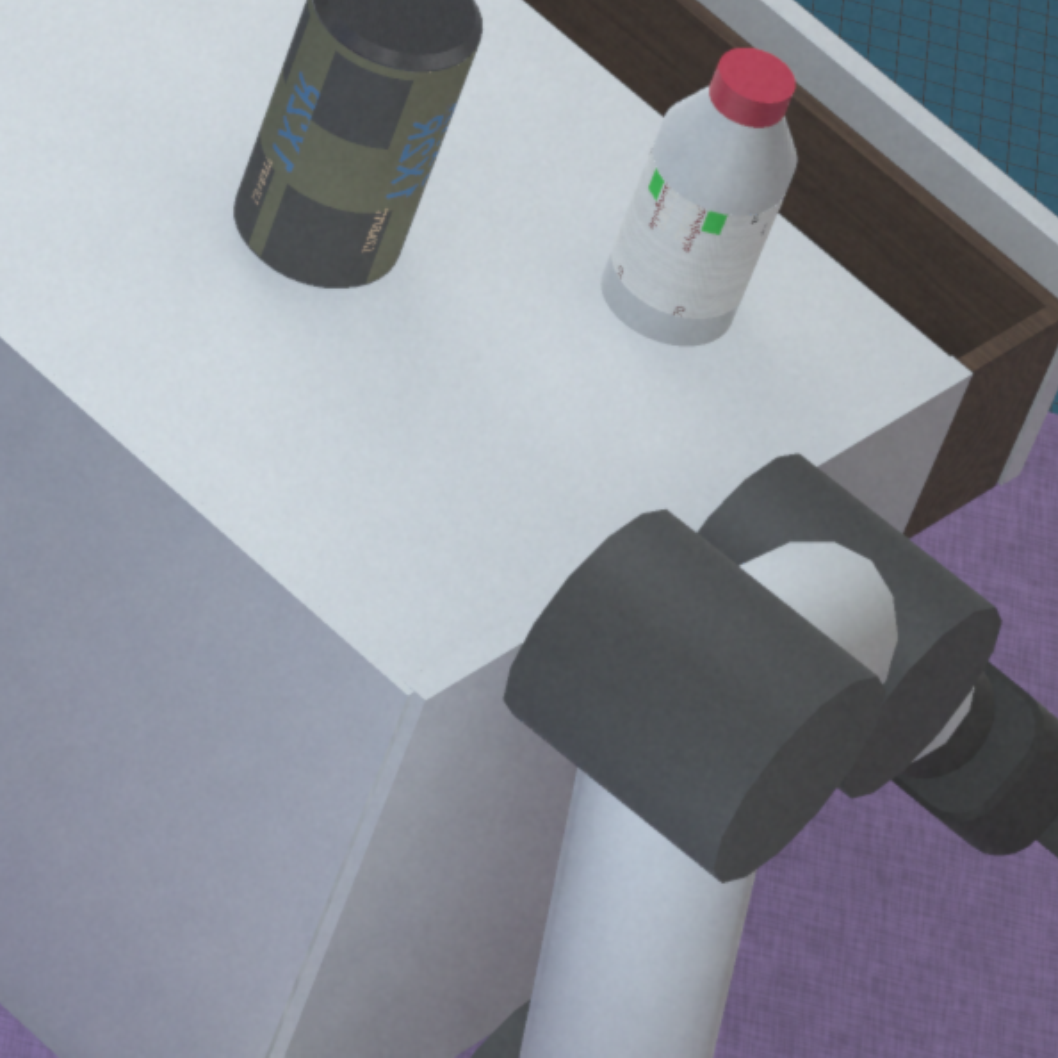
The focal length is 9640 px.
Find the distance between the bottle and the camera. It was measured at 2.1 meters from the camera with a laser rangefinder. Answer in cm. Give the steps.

Depth ≈ 210.0 cm (from the question)
No estimate is needed, so the answer is 210.0 cm.
